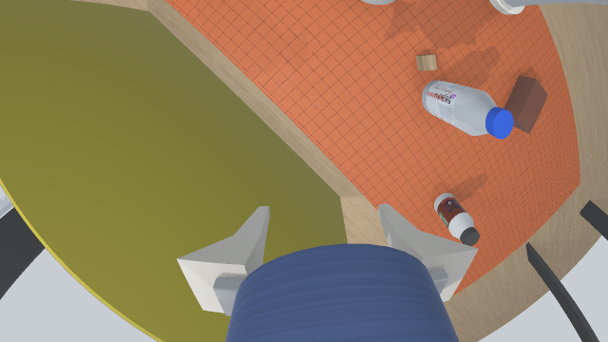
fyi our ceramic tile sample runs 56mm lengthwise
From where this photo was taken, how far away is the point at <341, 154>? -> Around 360mm.
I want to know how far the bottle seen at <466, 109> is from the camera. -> 211mm, roughly.
